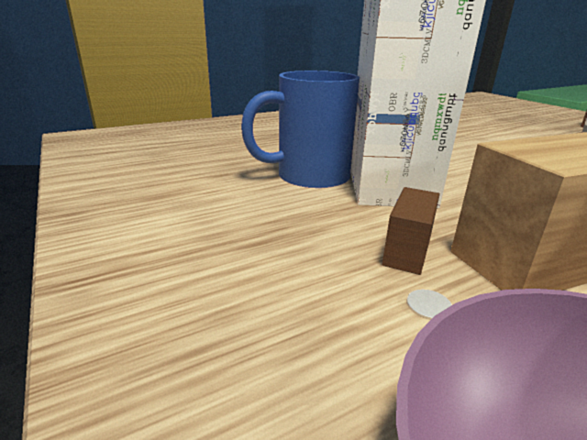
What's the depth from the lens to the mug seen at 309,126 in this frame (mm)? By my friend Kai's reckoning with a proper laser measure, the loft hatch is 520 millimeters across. 322
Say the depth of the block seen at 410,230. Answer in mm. 221
